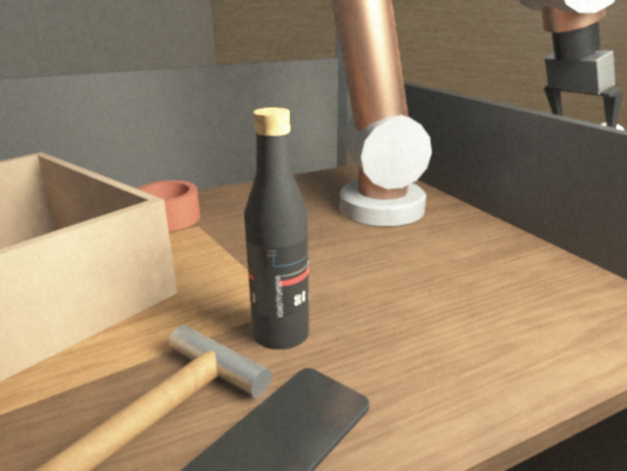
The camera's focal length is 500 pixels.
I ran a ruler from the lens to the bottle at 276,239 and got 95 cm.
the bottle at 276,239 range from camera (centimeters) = 95
